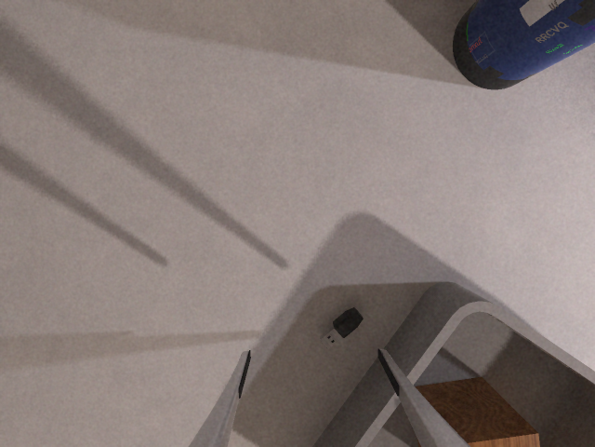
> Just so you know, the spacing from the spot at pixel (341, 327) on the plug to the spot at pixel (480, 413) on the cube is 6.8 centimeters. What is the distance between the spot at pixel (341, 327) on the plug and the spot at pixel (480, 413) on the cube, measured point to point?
6.8 centimeters
